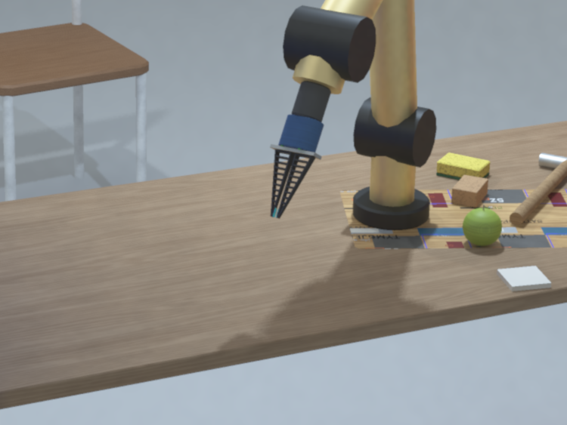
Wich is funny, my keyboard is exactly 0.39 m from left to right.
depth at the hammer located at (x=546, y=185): 3.58 m
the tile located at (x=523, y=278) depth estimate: 3.24 m
